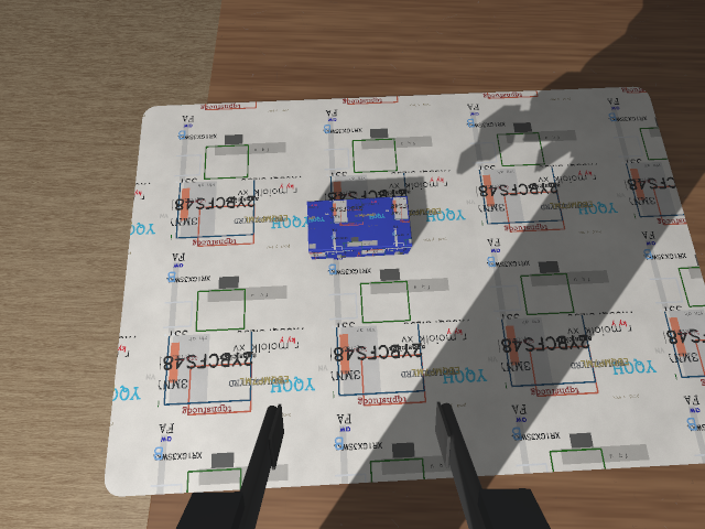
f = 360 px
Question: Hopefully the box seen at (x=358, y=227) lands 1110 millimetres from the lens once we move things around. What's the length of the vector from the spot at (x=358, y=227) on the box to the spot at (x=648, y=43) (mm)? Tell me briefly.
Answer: Roughly 420 millimetres in a straight line.

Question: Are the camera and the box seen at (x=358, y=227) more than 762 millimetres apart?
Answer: no

